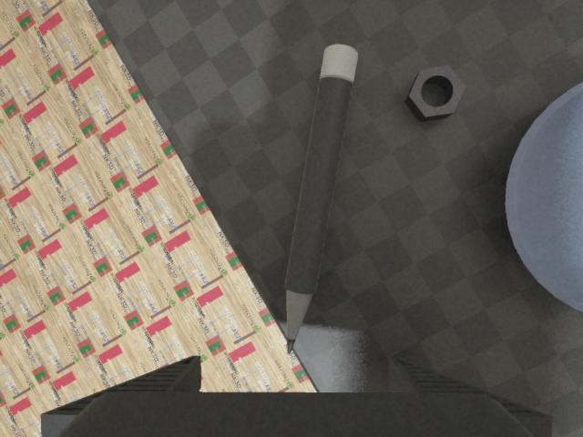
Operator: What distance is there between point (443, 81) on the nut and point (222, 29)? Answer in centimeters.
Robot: 10.2
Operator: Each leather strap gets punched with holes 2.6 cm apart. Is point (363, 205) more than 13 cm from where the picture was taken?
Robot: yep
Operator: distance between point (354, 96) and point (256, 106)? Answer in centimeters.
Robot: 4.5
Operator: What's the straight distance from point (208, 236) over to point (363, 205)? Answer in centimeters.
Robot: 78.7
